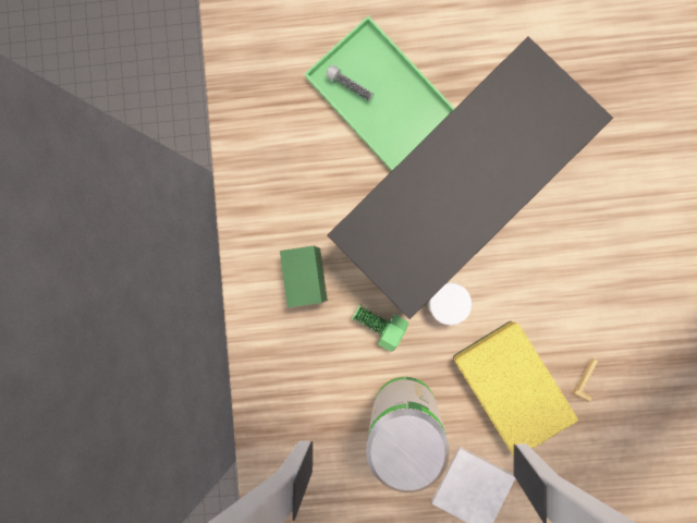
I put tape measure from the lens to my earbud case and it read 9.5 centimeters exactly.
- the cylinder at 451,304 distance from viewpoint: 43.4 centimeters
